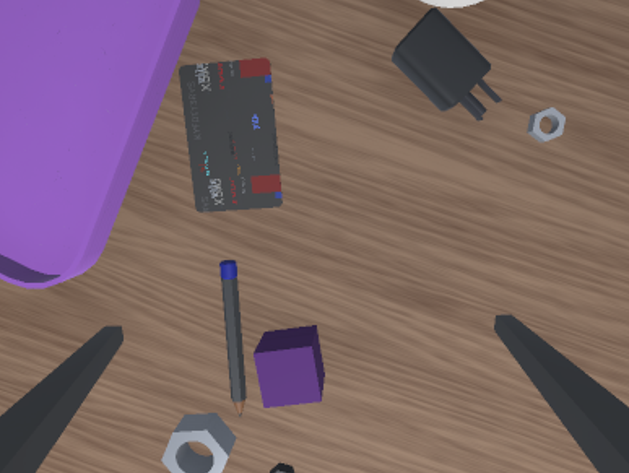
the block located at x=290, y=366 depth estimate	10 inches.
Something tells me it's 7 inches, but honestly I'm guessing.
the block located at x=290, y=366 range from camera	10 inches.
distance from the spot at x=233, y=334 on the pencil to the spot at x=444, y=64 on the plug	8 inches.
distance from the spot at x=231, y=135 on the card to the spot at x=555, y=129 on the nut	7 inches.
